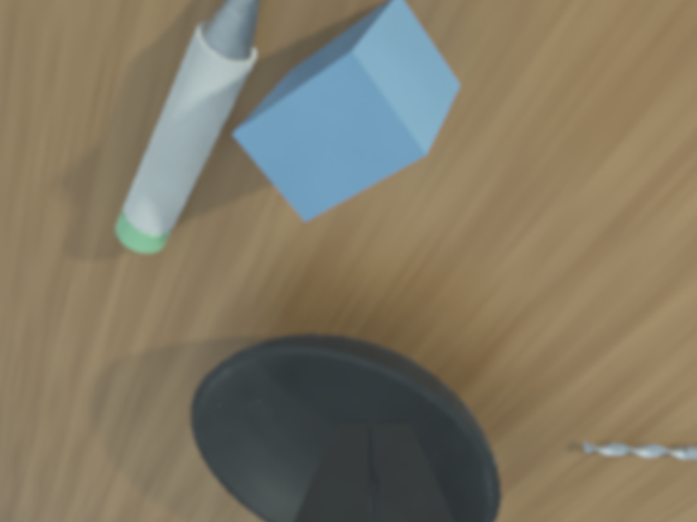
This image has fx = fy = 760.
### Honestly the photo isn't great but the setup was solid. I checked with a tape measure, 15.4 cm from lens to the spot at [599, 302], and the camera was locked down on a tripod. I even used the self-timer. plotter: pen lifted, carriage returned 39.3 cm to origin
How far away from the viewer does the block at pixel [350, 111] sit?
11.7 cm

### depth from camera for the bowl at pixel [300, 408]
19.9 cm

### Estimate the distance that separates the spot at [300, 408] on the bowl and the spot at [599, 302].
8.4 cm

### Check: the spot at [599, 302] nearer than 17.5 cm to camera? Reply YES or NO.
YES

